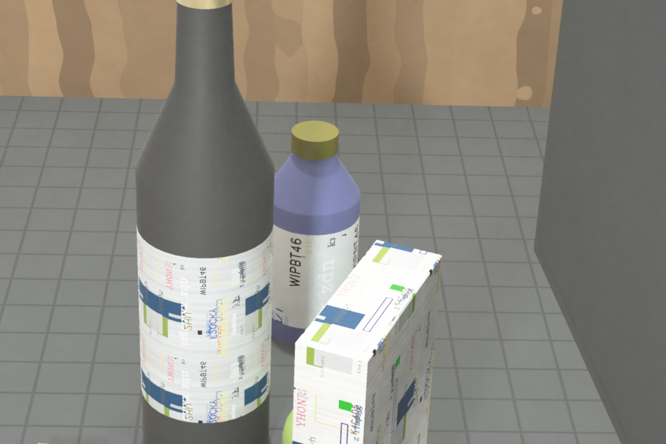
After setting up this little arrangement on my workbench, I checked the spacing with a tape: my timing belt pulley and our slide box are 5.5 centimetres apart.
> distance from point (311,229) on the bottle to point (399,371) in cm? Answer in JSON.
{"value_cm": 25.7}
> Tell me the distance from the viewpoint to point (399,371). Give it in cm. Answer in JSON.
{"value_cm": 74.4}
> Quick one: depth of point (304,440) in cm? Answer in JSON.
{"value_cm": 72.4}
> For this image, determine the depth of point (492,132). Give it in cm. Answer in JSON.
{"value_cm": 132.3}
